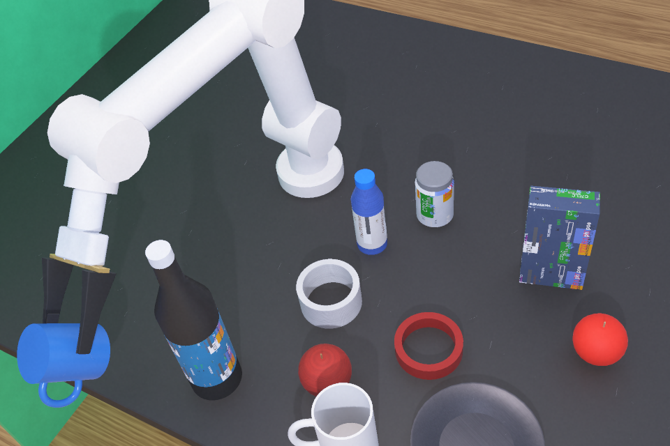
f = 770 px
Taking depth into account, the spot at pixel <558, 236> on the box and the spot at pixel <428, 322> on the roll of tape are 0.222 m apart.
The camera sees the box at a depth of 1.073 m.
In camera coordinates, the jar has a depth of 1.197 m.
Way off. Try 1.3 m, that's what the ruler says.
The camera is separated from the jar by 1.3 m.
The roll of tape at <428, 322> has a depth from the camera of 1.229 m.
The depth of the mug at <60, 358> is 1.07 m.
